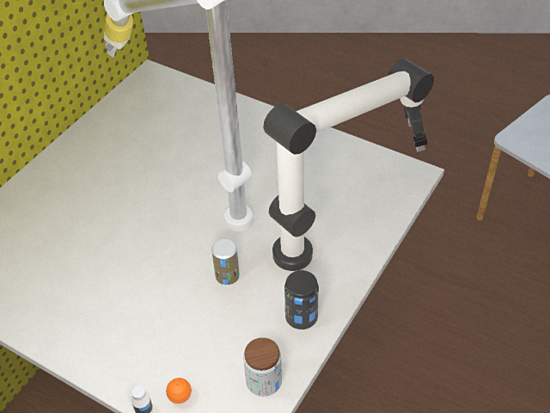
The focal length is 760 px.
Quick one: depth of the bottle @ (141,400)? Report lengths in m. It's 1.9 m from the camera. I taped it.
1.9 m

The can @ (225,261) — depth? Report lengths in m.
2.2 m

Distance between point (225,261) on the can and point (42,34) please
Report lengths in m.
1 m

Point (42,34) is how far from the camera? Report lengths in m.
2.4 m

